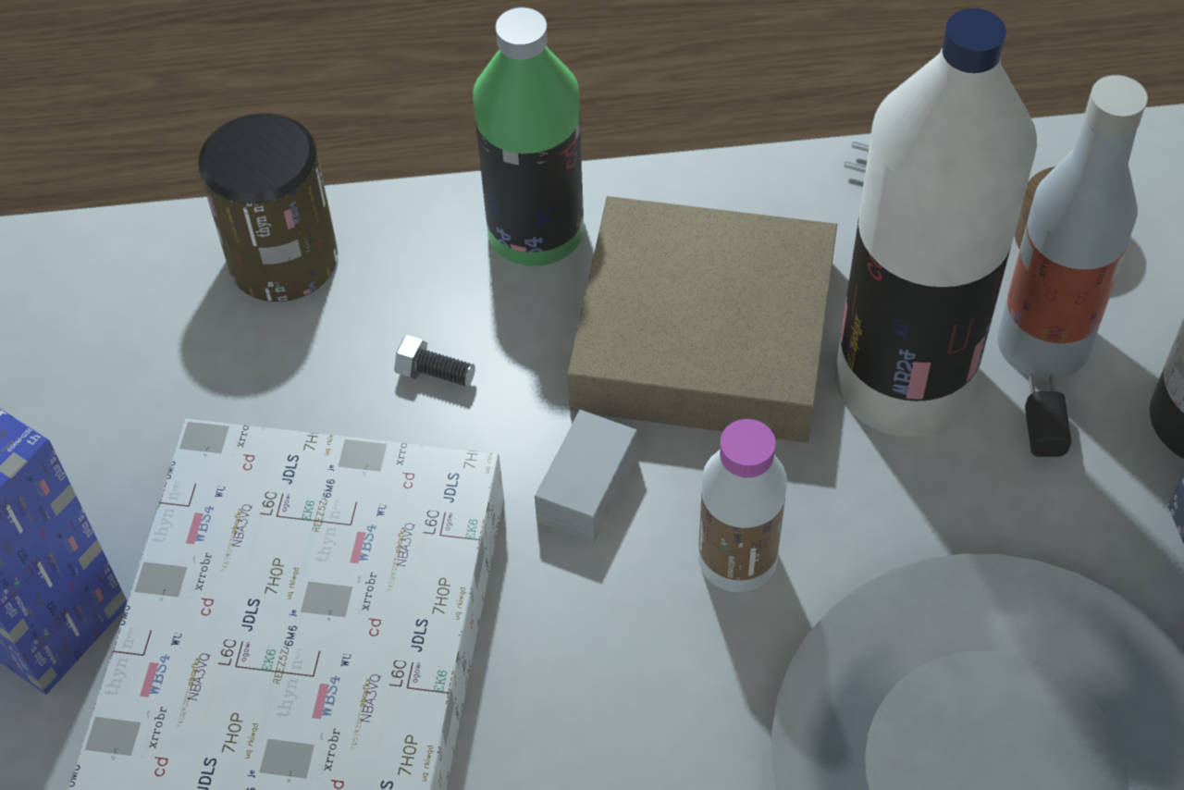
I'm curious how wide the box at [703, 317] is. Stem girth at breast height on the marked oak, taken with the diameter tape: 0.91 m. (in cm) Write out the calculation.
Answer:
Distance from the camera ≈ 118.4 cm
Endpoints: (584, 302), (822, 333)
Size in the image = sqrt((822 - 584)^2 + (333 - 302)^2) = 240 px
Focal length ≈ 1880 px
True size = distance from the camera * size in the image / focal length = 118.4 * 240 / 1880 = 15.1 cm
